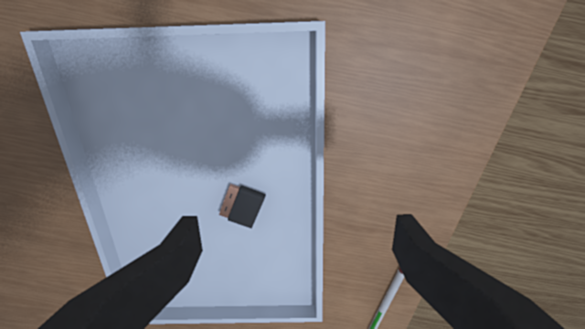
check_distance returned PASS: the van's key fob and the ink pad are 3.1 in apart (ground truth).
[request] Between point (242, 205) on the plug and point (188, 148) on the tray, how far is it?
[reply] 2.6 in
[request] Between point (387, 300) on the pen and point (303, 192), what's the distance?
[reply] 6 in
